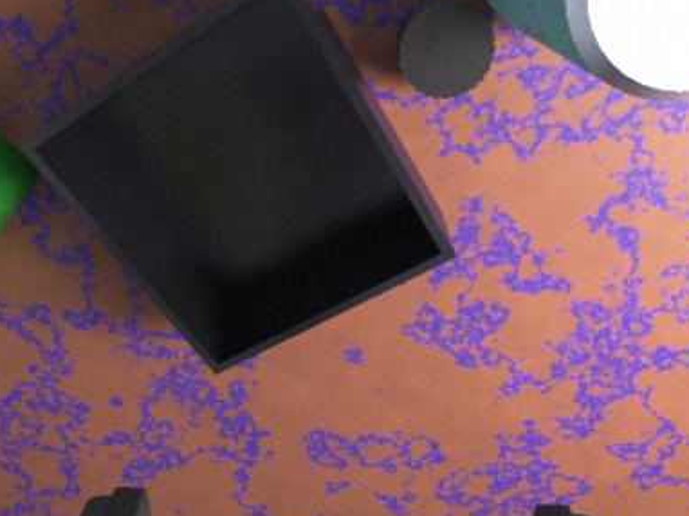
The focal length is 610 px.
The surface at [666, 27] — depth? Roughly 0.155 m
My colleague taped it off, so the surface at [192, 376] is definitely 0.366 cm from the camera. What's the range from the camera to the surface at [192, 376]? I think there's been a mix-up: it looks like 0.366 m, not 0.366 cm.
